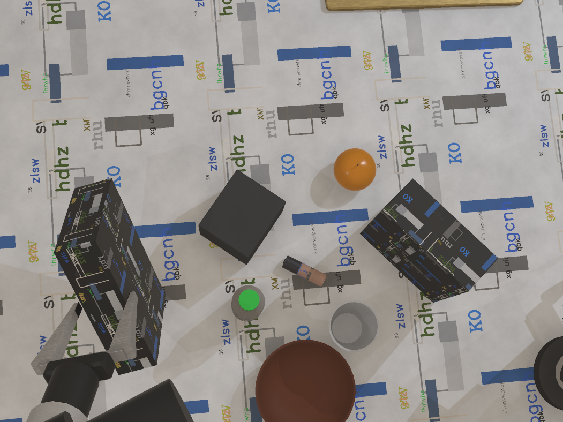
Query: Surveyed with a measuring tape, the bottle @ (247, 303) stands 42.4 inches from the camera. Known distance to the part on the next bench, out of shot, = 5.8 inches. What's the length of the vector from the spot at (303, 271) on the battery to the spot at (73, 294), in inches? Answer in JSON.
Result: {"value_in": 11.8}
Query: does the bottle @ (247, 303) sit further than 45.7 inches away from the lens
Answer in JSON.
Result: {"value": false}
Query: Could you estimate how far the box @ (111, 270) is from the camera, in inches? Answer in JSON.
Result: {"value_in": 38.6}
